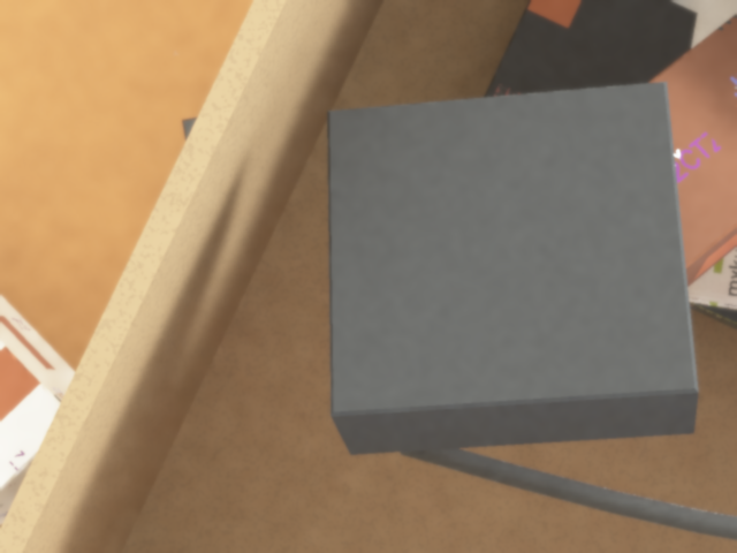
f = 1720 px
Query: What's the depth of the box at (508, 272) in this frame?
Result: 39.2 cm
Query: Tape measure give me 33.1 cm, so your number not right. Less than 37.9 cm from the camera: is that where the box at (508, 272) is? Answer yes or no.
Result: yes
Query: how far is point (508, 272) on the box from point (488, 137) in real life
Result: 3 cm
